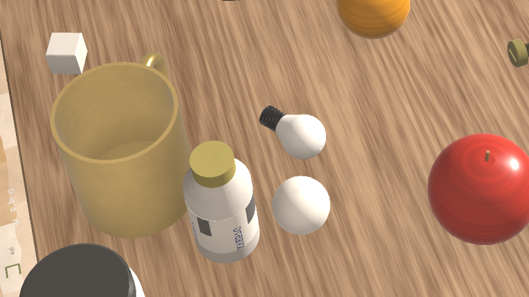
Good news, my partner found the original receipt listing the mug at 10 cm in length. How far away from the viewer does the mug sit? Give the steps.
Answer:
Real size ≈ 10.0 cm (given)
Opposite edges: (98, 65), (154, 233)
Apparent size = √((154 - 98)² + (233 - 65)²) = 177 px
Focal length ≈ 1120 px
Depth = focal length · real size / apparent size = 1120 · 10.0 / 177 = 63.3 cm
